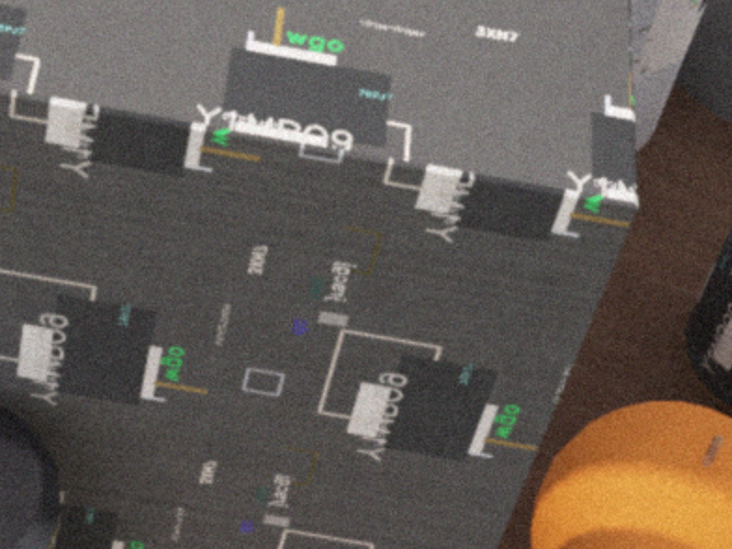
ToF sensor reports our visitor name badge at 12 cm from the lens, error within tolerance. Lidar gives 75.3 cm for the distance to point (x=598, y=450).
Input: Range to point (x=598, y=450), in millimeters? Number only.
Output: 753
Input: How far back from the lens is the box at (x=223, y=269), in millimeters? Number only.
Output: 556
